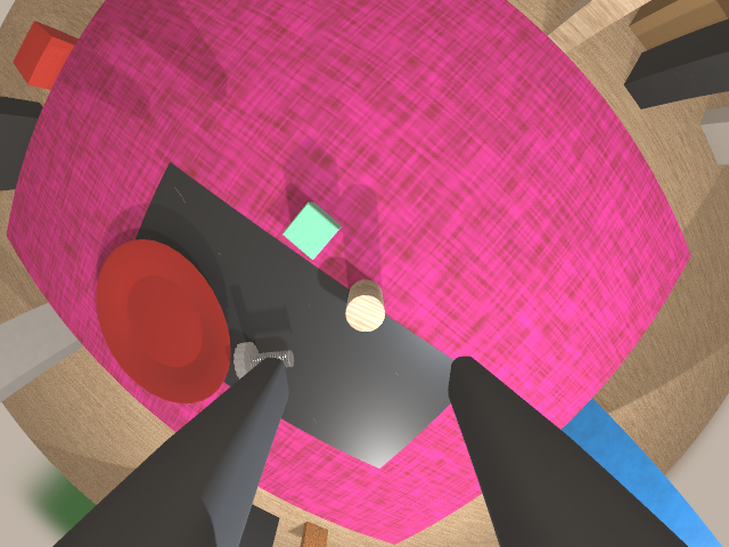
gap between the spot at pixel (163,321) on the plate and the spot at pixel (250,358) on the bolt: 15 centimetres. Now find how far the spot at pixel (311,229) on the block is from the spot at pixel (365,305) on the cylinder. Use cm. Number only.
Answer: 9.2
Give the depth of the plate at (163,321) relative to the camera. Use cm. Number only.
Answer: 37
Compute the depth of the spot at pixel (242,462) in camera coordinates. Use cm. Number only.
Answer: 5.9
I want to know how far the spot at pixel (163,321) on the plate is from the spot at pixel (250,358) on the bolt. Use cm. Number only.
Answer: 15
